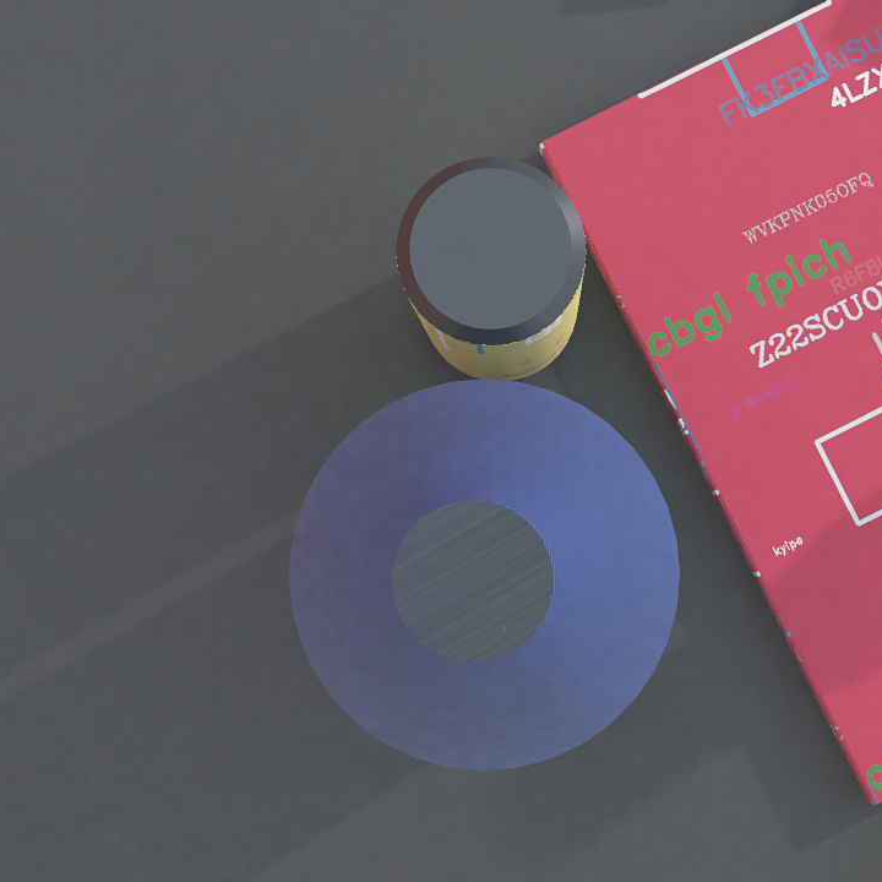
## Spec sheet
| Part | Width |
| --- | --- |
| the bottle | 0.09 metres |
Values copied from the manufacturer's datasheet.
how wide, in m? It's 0.09 metres.
